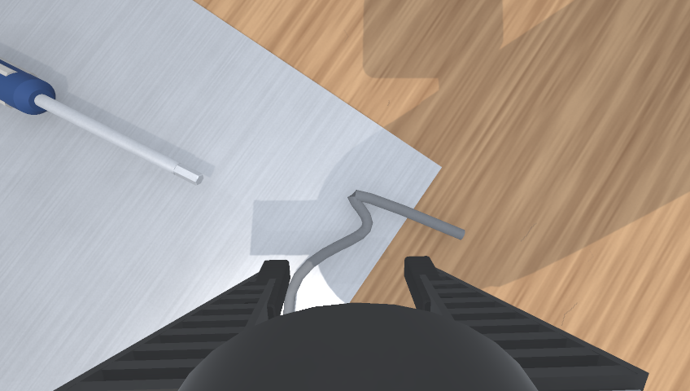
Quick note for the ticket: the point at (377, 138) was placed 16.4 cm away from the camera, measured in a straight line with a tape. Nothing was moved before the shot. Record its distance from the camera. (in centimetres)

16.4 cm

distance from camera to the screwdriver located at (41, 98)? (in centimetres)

15.6 cm

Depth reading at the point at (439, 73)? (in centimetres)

16.9 cm

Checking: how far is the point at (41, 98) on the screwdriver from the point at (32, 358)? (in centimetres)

13.2 cm

